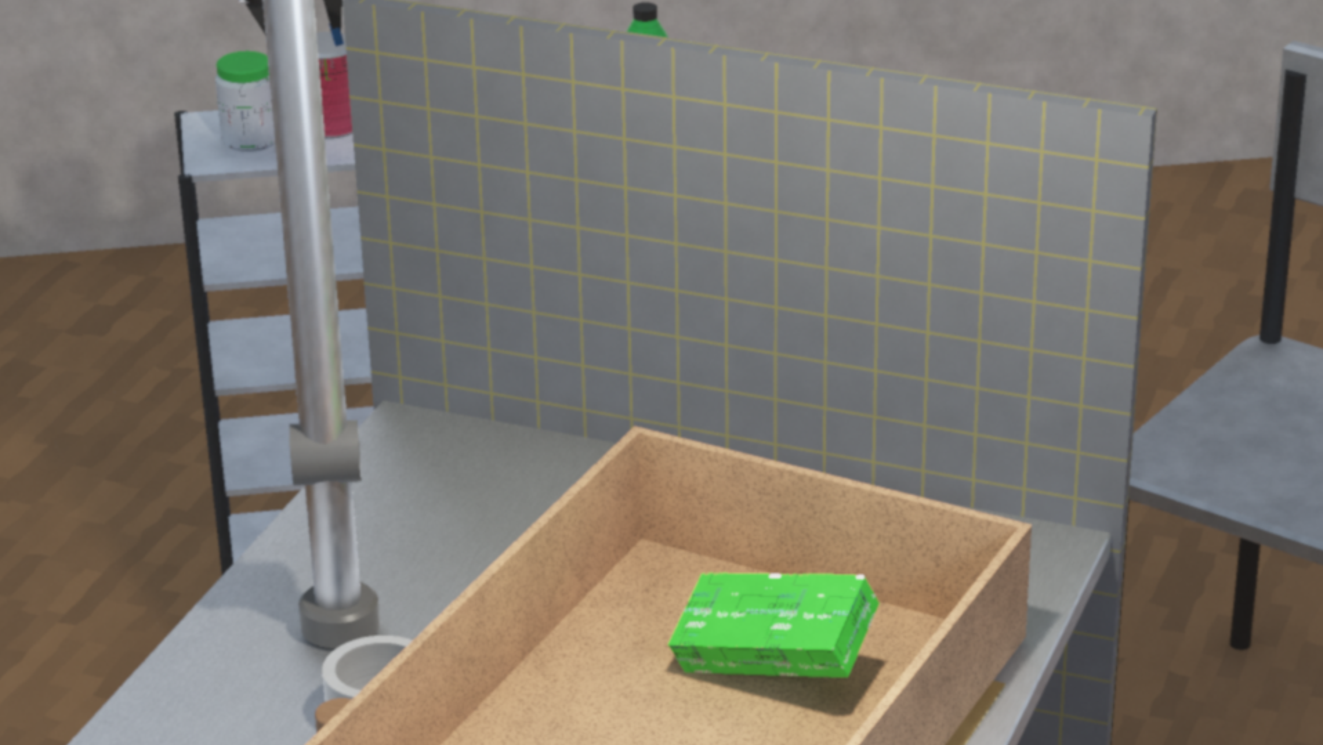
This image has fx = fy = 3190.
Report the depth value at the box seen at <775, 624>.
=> About 9.2 feet.
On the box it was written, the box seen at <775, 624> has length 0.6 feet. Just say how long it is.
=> According to the information above, 0.6 feet.
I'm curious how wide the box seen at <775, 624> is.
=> 0.3 feet wide.
